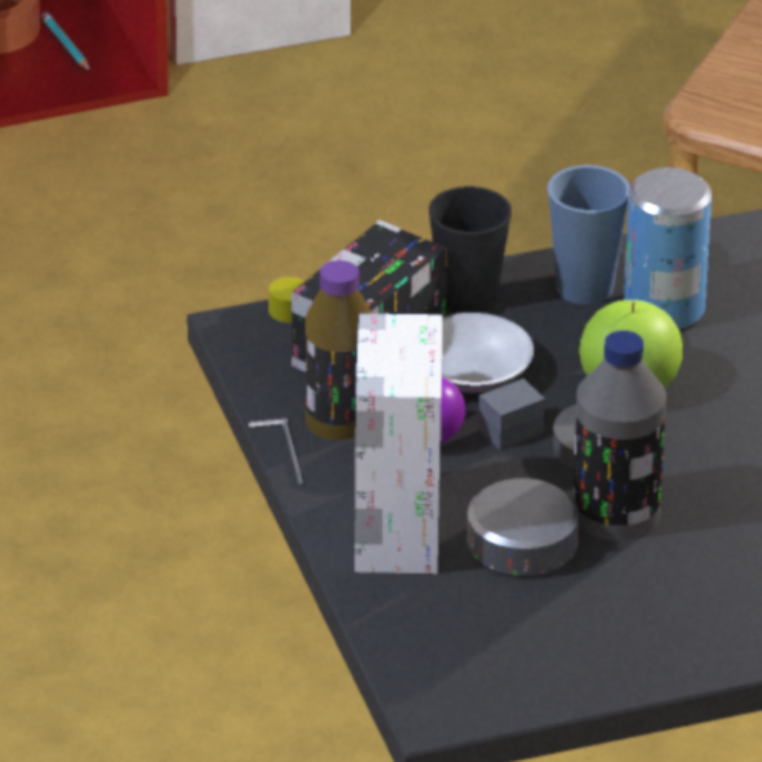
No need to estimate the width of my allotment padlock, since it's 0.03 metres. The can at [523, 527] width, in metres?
0.08

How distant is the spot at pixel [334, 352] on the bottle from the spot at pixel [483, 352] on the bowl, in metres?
0.18

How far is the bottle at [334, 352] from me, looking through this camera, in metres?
4.06

